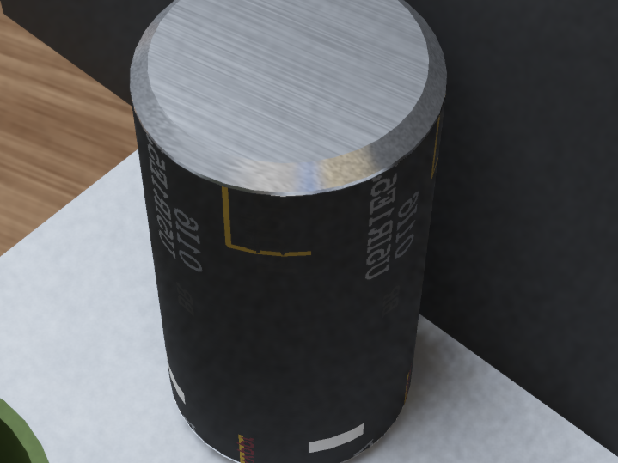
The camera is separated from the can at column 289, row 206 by 10.5 in.
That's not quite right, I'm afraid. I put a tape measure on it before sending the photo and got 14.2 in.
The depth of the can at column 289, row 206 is 14.2 in.
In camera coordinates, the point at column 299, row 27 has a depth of 15.2 in.
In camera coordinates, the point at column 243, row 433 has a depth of 18.1 in.
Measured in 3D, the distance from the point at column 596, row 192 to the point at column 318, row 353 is 3.8 in.
